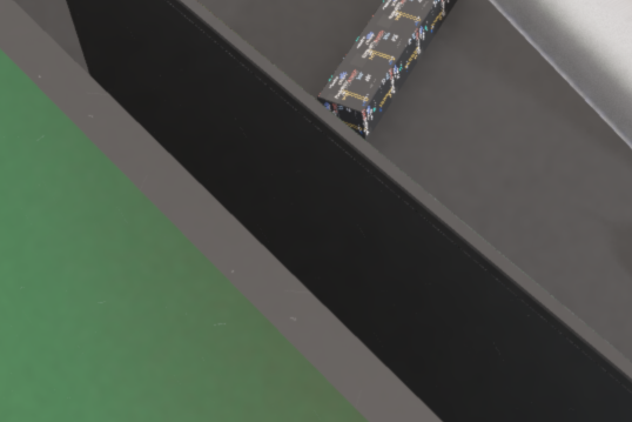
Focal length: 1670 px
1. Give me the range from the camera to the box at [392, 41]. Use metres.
The depth is 1.47 m.
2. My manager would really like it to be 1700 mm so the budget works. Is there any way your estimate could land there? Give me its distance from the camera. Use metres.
1.47 m, roughly.
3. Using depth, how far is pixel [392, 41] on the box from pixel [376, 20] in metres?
approx 0.03 m
